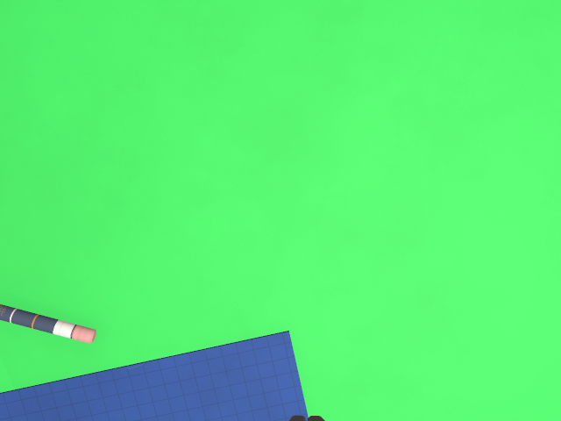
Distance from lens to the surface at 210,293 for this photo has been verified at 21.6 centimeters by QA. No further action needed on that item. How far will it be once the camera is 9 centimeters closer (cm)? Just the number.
12.6
